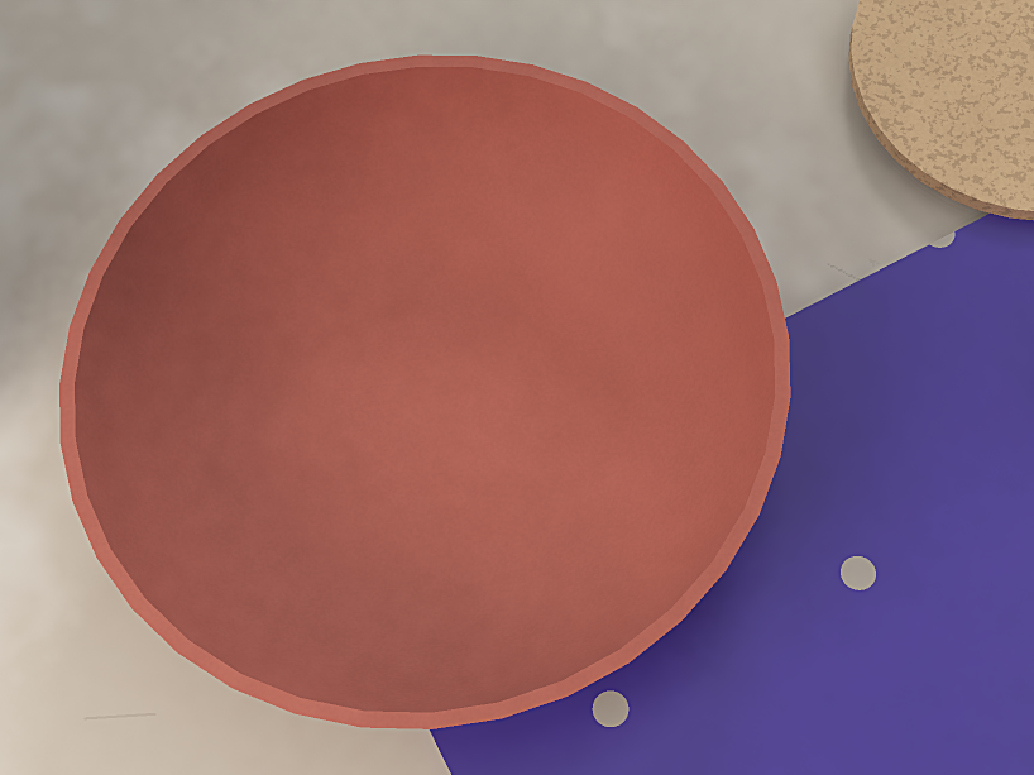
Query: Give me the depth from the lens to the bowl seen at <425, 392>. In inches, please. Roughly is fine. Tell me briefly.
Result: Maybe 12 in.
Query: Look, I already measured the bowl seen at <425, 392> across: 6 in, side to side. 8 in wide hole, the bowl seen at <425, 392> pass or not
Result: Yep
